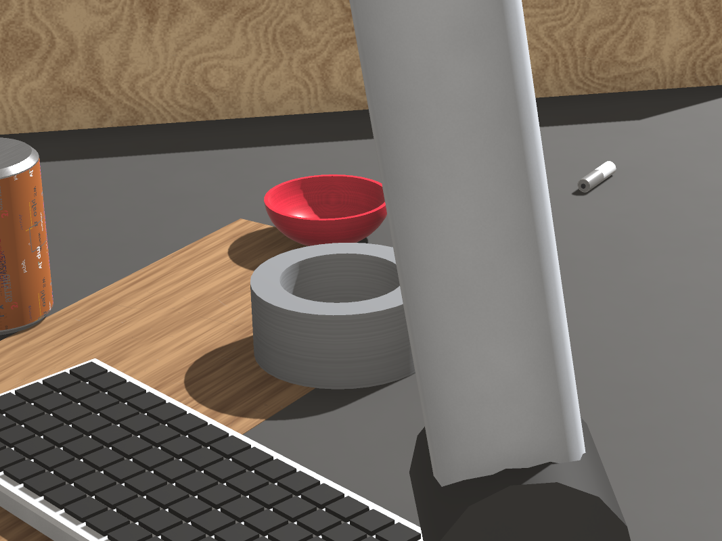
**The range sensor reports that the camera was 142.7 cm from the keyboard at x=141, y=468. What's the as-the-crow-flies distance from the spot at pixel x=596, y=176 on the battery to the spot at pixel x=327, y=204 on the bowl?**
Straight line: 27.5 cm.

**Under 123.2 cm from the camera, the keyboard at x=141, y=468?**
No.

